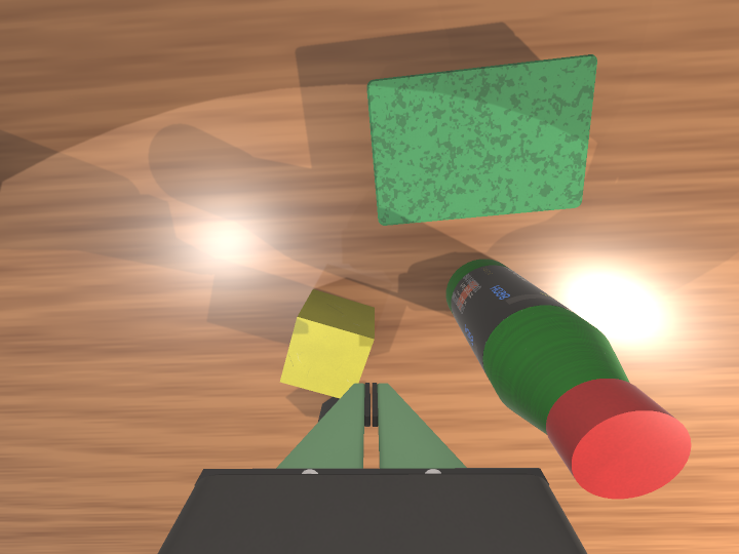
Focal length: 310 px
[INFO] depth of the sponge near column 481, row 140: 143 millimeters.
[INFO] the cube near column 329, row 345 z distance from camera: 165 millimeters.
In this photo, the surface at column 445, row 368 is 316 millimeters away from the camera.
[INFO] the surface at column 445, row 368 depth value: 316 millimeters.
